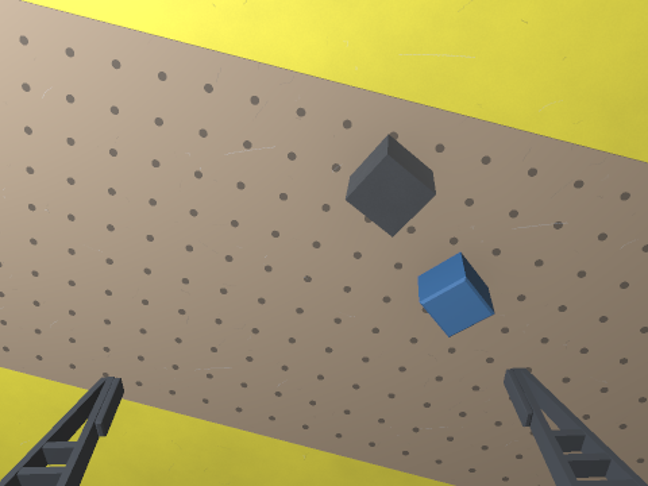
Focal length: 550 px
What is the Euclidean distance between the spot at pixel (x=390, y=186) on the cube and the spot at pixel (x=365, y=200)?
Somewhere around 13 mm.

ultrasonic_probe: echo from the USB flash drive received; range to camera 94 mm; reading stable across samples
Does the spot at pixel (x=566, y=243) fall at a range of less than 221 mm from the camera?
no

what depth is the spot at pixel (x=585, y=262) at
That's 282 mm.

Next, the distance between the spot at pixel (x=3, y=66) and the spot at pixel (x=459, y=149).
Straight line: 227 mm.

